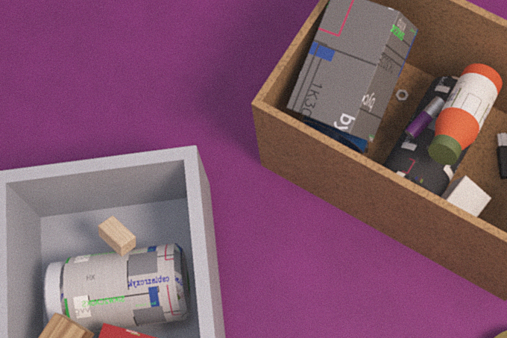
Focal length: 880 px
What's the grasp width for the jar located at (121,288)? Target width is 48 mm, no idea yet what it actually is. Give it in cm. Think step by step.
Distance: about 87.7 cm
Edges: (111, 251), (121, 327)
Span in pixels = sqrt((121 - 111)^2 + (327 - 251)^2) = 77 px
Physical span = distance * span in pixels / focal length = 87.7 * 77 / 880 = 7.7 cm
